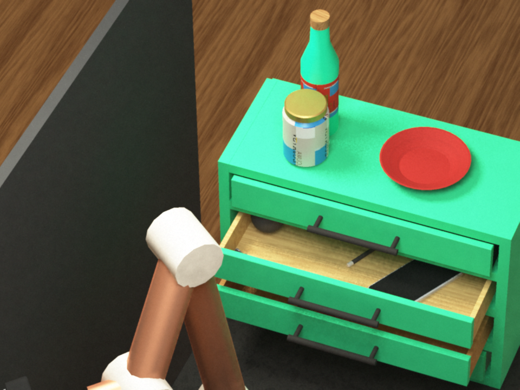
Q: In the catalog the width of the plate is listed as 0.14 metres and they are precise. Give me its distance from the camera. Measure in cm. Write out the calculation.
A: Real size: about 14.0 cm, as given
Edges: (379, 158), (470, 158)
Size in the image = 470 - 379 = 91 px
Focal length: about 2680 px
Distance = focal length * real size / size in the image = 2680 * 14.0 / 91 = 412.3 cm
